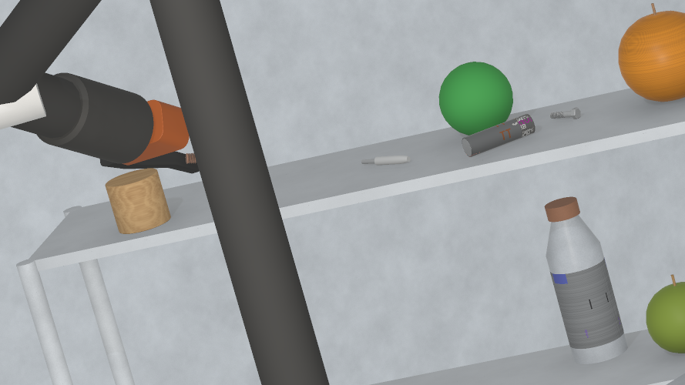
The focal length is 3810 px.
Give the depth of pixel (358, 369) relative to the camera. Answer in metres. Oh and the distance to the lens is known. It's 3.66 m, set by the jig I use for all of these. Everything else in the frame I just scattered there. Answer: 3.66
